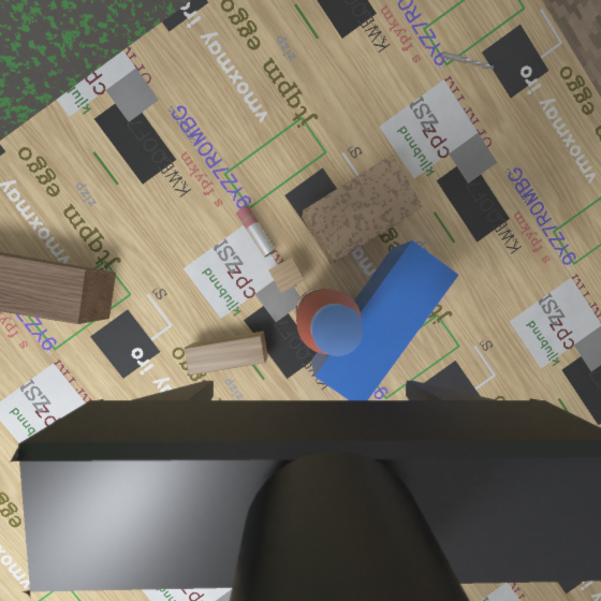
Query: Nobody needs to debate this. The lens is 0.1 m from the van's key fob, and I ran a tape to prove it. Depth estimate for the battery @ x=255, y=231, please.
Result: 0.26 m
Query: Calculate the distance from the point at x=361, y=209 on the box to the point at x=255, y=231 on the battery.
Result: 0.1 m
